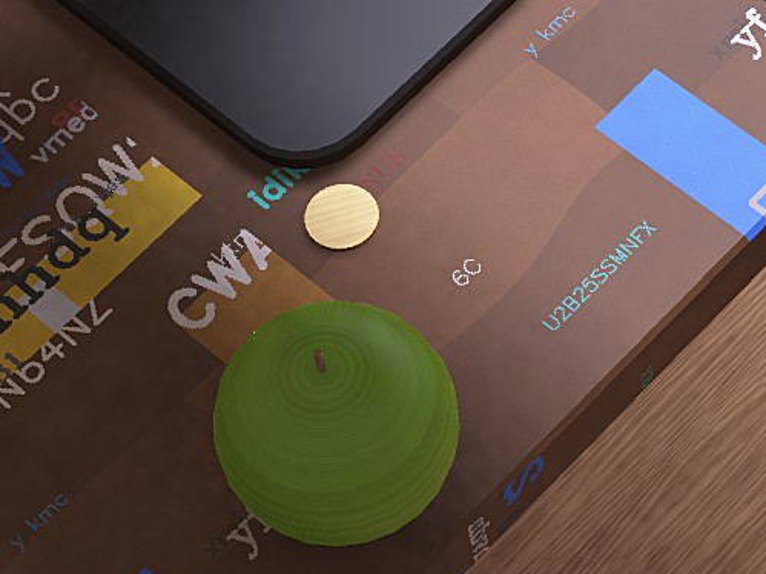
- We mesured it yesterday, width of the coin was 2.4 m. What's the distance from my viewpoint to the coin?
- approx. 101 cm
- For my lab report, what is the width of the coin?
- 2.4 m can't be right. It looks like about 2.4 cm.
